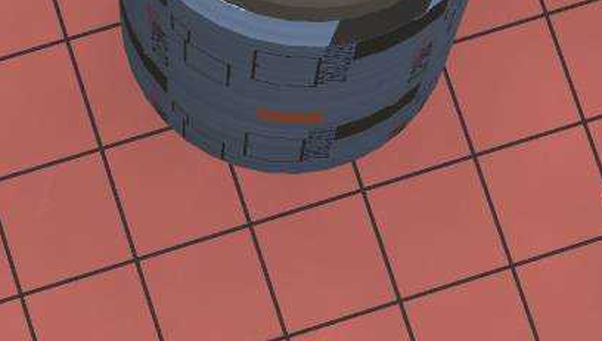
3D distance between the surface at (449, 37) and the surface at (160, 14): 7.9 cm
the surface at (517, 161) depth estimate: 74.2 cm
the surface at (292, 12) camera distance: 59.7 cm
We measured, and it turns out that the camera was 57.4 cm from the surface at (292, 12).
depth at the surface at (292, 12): 57.4 cm
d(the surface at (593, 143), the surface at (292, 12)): 16.3 cm
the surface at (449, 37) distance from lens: 65.1 cm
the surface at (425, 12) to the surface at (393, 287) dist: 13.2 cm
